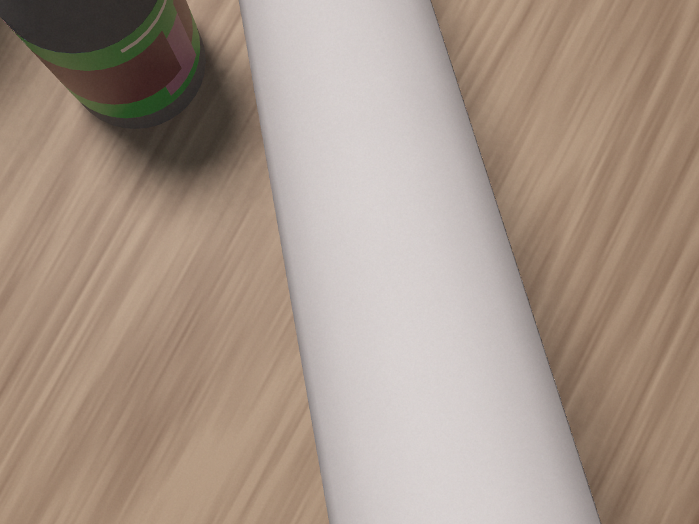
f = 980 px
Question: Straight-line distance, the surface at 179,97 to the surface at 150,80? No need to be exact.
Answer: Roughly 0.03 metres in a straight line.

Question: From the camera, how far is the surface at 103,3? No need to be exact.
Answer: 0.27 metres or so.

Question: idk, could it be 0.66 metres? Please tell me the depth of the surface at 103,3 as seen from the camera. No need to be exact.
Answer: It's roughly 0.27 metres from the lens.

